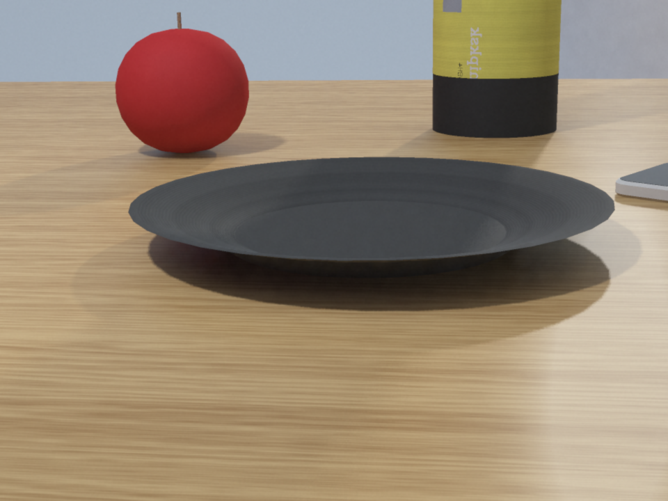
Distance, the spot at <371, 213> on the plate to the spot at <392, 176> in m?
0.05
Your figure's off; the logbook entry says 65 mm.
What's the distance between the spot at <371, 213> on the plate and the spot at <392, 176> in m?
0.065
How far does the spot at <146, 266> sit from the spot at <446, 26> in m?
0.479
